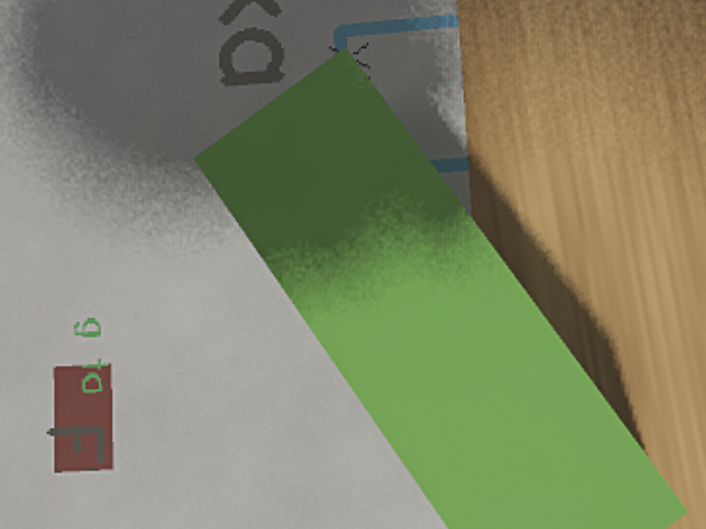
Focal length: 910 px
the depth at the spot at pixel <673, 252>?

The camera is 23.8 cm from the spot at pixel <673, 252>.

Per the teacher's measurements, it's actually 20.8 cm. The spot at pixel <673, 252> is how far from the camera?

According to the information above, 20.8 cm.

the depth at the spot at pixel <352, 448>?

The depth is 21.7 cm.

